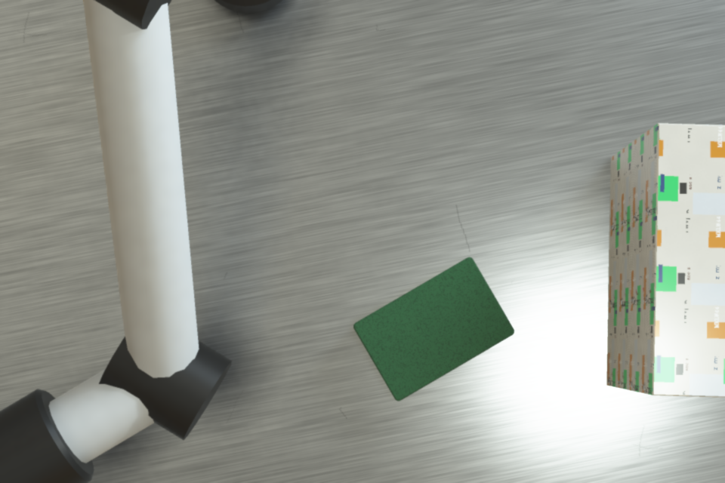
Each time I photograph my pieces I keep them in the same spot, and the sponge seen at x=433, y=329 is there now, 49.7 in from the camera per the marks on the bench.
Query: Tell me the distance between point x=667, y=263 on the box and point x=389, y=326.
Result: 9.5 in.
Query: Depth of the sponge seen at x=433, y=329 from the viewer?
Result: 49.7 in.
